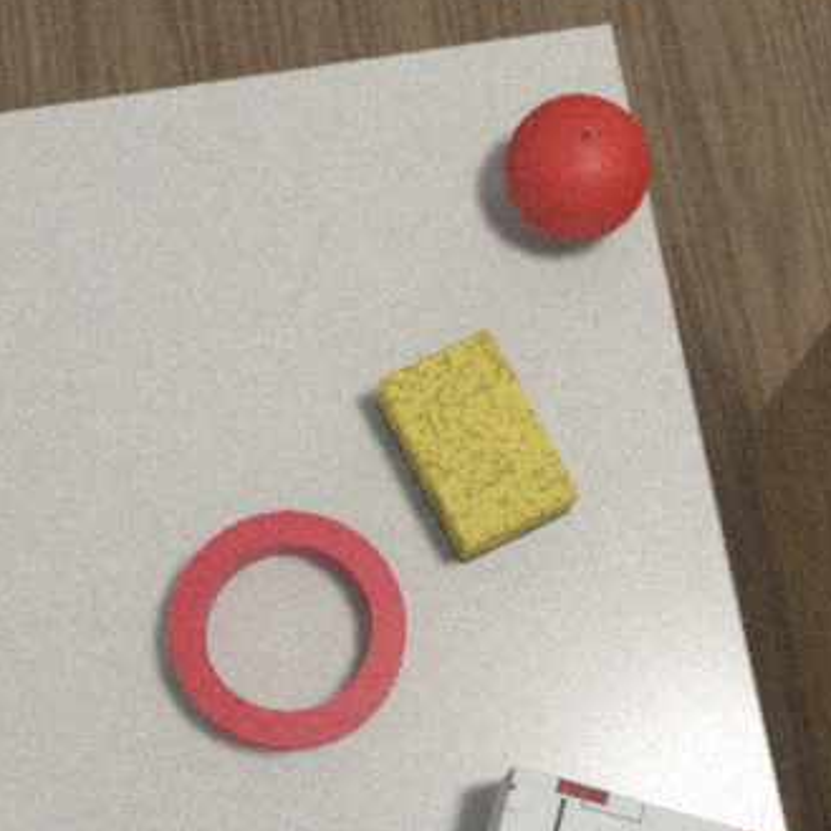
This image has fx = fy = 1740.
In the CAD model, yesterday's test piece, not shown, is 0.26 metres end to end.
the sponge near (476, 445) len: 0.09 metres
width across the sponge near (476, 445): 0.06 metres
